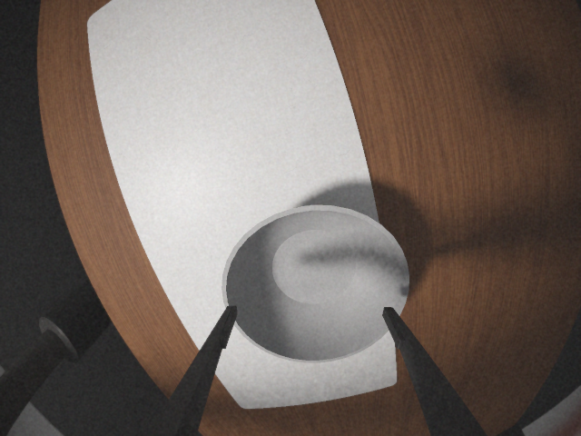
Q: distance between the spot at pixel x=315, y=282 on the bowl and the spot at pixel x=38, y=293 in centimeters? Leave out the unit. 51.1
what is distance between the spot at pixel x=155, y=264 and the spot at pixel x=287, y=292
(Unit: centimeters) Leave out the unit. 12.2
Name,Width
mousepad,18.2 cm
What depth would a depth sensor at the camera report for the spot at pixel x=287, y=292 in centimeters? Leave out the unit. 20.5
